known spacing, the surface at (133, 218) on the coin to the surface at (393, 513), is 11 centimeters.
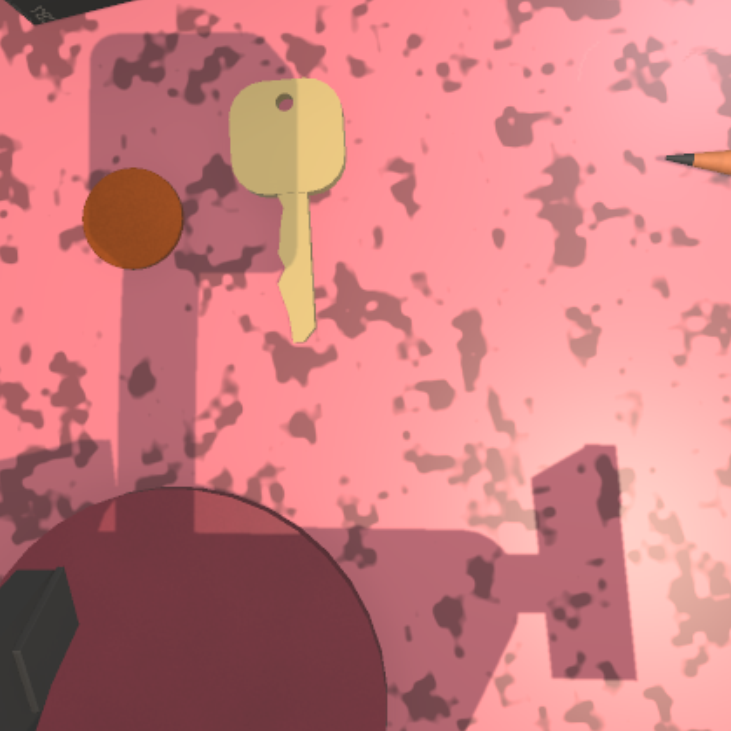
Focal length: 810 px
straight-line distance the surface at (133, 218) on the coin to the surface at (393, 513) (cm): 11
